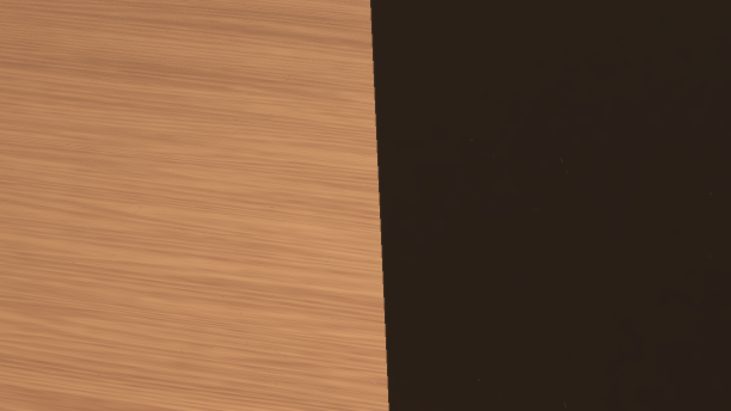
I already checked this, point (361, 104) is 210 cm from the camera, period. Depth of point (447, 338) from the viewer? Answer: about 117.4 cm
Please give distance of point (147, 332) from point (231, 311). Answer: about 6 cm
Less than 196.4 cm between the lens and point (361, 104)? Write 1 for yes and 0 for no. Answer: 0
